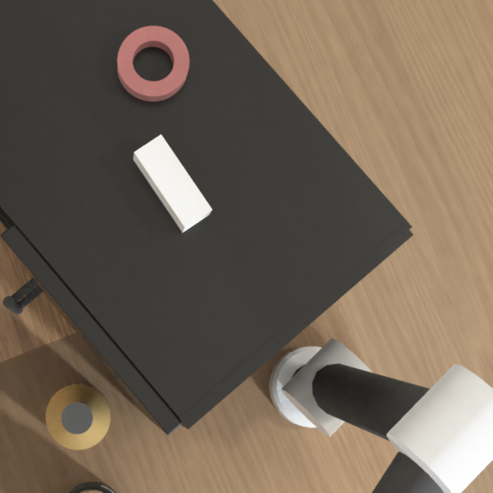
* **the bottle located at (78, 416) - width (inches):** 2.5
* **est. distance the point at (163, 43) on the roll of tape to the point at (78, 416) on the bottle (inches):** 16.4
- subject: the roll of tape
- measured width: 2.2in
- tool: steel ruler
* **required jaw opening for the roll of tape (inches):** 2.2
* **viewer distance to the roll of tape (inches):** 41.7
